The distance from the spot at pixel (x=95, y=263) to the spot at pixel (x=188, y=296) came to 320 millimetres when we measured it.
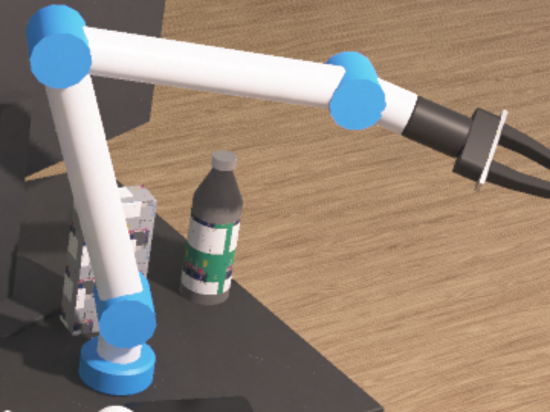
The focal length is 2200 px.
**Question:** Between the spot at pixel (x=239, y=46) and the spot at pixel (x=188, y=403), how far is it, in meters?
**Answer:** ~2.76 meters.

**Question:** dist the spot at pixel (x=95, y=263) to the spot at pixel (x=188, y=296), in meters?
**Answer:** 0.32 meters.

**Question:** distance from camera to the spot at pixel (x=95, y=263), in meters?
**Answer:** ~2.69 meters.

